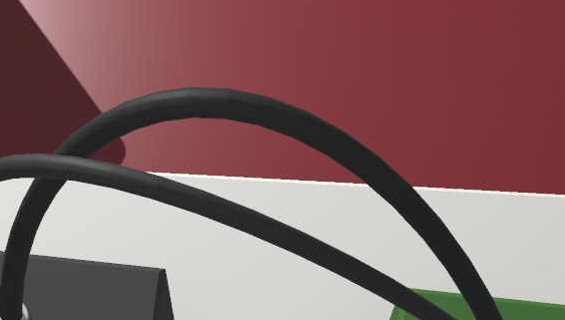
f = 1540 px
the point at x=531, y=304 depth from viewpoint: 567 mm
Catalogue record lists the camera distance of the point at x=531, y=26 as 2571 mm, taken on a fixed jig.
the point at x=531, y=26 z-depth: 2571 mm
